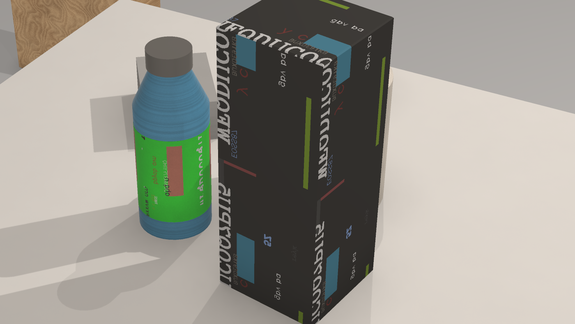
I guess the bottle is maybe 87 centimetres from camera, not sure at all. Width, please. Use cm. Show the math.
Depth ≈ 74.3 cm
Endpoints: (134, 140), (209, 135)
Size in the image = √((209 − 134)² + (140 − 135)²) = 75 px
Focal length ≈ 1140 px
Real size = depth × size in the image / focal length = 74.3 × 75 / 1140 = 4.9 cm
